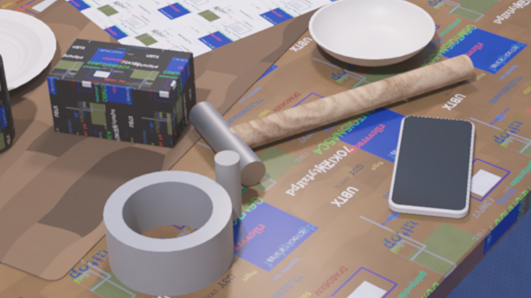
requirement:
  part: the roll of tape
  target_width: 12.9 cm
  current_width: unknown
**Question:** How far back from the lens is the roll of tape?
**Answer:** 95.8 cm

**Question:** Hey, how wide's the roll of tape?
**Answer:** 10.3 cm

